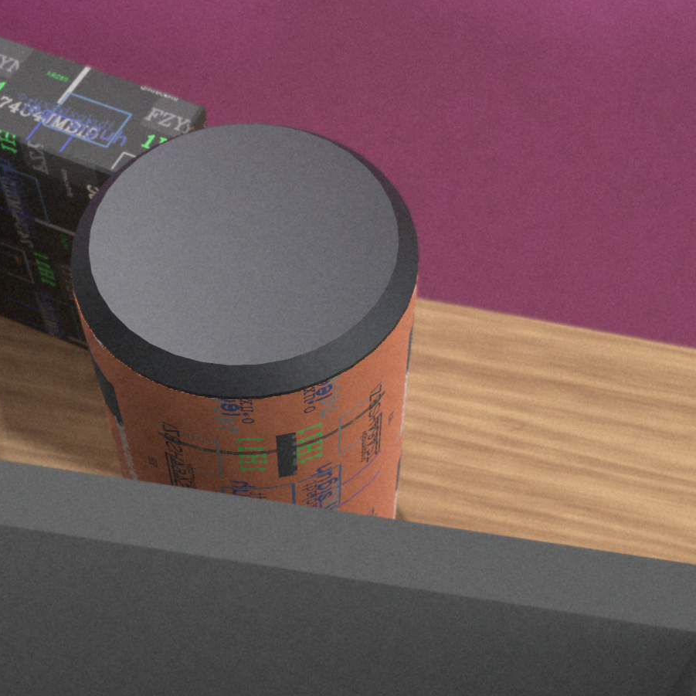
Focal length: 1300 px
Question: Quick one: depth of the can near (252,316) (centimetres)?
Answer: about 23 cm

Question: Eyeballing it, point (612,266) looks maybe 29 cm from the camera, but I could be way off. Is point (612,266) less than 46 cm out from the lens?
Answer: no

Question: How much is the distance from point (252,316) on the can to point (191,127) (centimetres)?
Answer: about 9 cm

